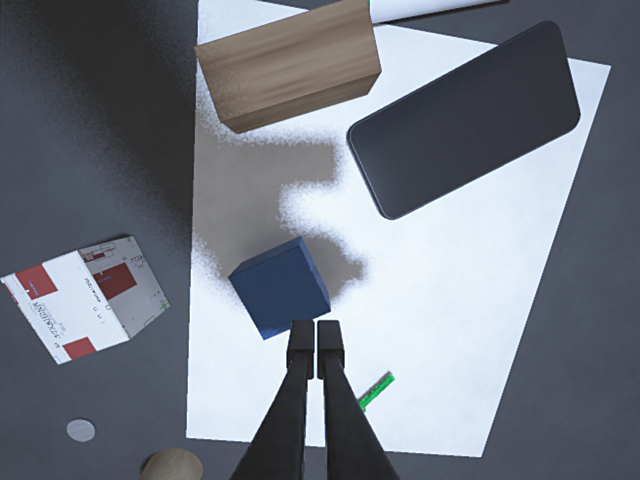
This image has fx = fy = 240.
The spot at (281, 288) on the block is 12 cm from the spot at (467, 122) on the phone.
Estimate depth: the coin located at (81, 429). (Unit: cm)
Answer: 15 cm
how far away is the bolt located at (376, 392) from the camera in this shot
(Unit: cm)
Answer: 14.8 cm
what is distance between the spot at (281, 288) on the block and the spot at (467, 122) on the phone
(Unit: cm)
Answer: 12 cm
